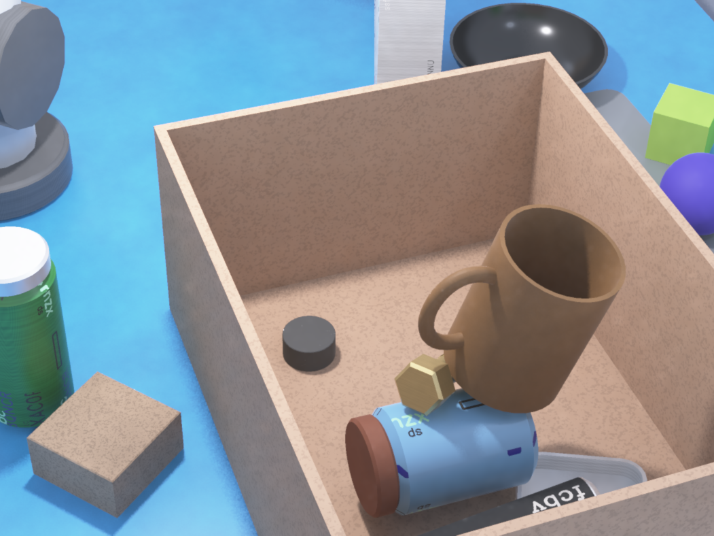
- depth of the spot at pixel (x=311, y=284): 1.15 m
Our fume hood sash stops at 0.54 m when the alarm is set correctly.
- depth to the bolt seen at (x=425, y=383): 0.92 m
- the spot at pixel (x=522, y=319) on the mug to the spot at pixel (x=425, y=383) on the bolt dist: 0.08 m
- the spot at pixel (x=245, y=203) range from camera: 1.08 m
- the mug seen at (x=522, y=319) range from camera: 0.88 m
